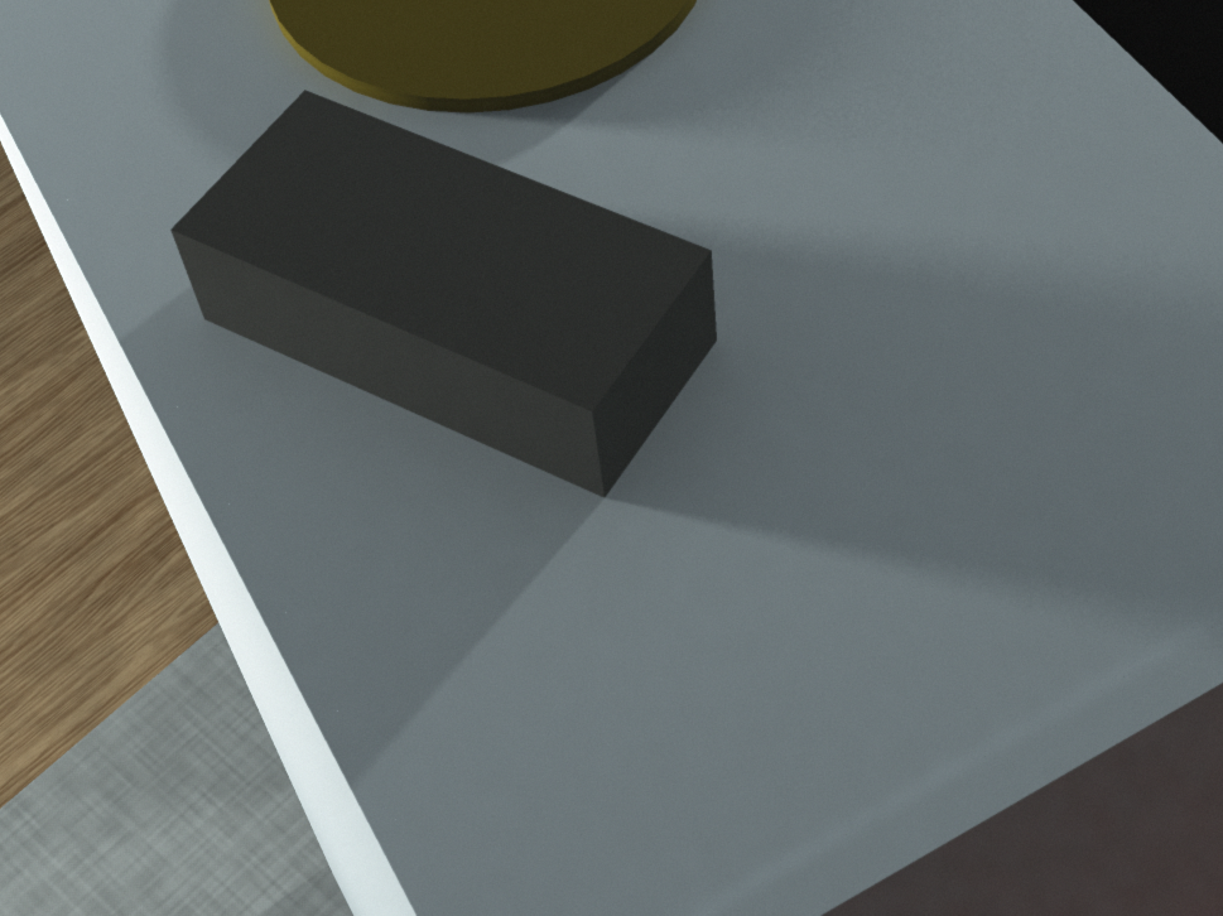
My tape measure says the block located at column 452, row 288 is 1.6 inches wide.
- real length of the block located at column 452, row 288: 3.2 inches
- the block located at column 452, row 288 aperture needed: 1.6 inches
